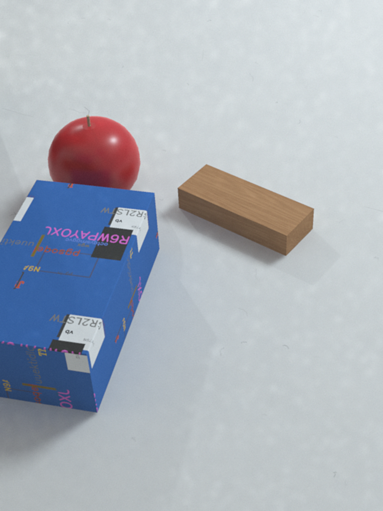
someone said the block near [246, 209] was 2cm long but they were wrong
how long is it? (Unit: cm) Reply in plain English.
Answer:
11.6cm, roughly.
